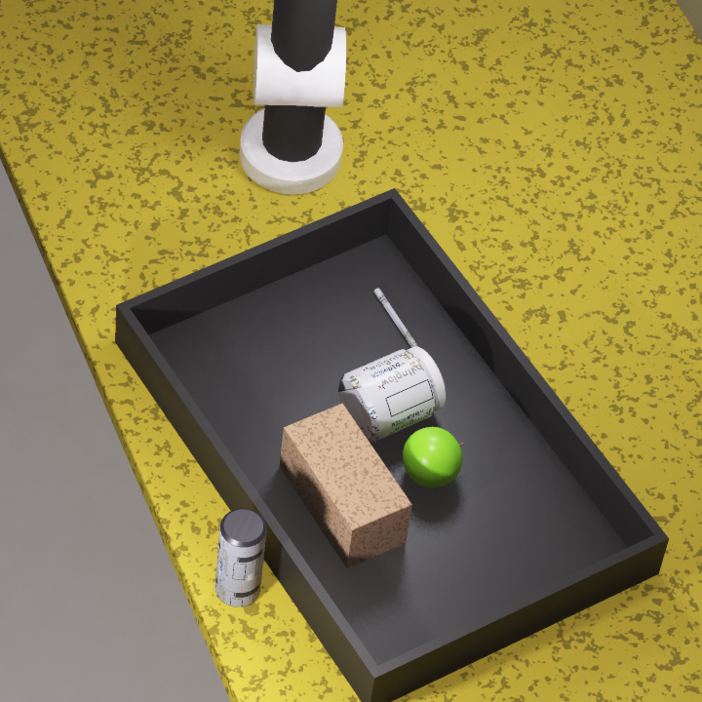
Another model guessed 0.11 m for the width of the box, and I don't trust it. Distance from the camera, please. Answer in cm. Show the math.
Real span: about 10.6 cm
Edges: (308, 509), (381, 460)
Apparent span = sqrt((381 - 308)^2 + (509 - 460)^2) = 88 px
Focal length: about 3100 px
Depth = focal length * real span / apparent span = 3100 * 10.6 / 88 = 373.4 cm
